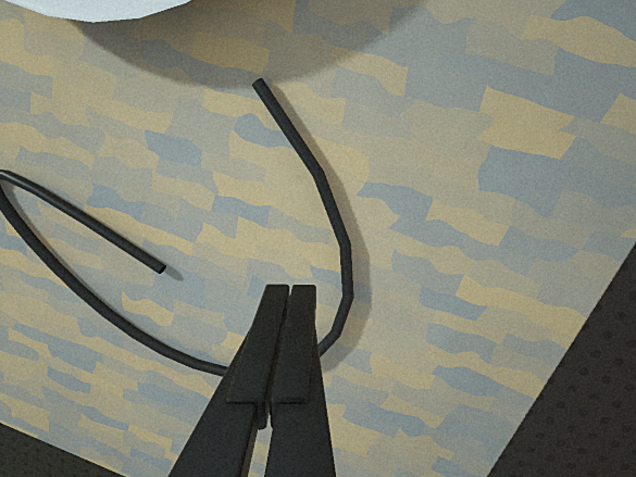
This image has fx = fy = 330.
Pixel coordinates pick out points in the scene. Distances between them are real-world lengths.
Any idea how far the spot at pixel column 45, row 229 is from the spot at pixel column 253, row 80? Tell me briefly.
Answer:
About 16.4cm.
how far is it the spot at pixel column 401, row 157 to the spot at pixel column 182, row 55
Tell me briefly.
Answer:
Looks like 11.8cm.
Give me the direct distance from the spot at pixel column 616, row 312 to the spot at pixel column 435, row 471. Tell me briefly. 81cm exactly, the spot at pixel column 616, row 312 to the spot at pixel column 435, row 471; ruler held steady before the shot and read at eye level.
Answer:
From what you told me, 81cm.
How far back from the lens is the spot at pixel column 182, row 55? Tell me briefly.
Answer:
That's 15.8cm.
